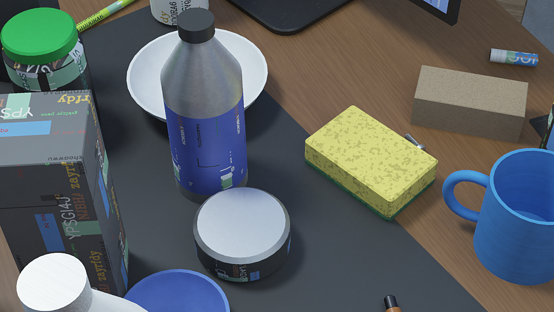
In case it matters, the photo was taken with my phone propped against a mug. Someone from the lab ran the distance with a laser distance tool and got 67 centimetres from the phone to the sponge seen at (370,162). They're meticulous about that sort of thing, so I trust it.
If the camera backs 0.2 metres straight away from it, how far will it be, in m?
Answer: 0.87
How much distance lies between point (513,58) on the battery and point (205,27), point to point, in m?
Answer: 0.34
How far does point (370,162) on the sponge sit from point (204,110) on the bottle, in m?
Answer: 0.149
